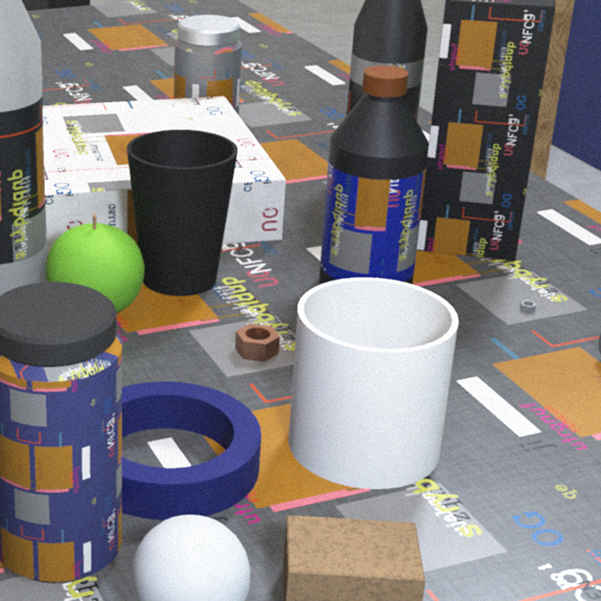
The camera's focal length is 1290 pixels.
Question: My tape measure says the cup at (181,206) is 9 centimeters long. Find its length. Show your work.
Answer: Physical size = 9.0 cm (from the question)
There's nothing to calculate: the length is 9.0 cm.
